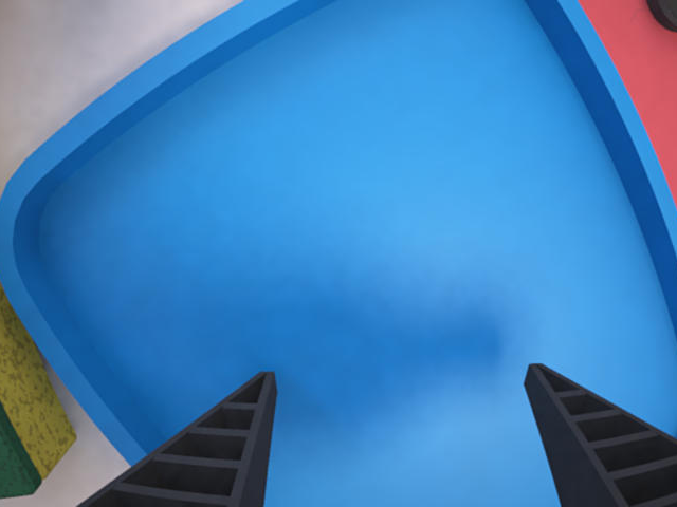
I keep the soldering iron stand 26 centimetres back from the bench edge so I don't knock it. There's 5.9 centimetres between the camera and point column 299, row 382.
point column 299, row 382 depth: 5.9 centimetres
